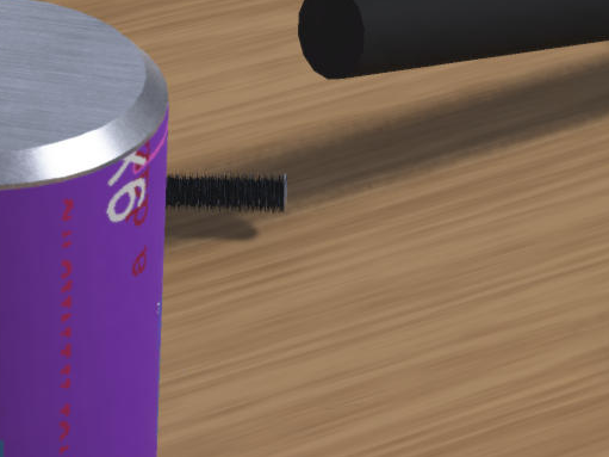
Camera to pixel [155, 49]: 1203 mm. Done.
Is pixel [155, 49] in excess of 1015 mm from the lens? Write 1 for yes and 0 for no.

1

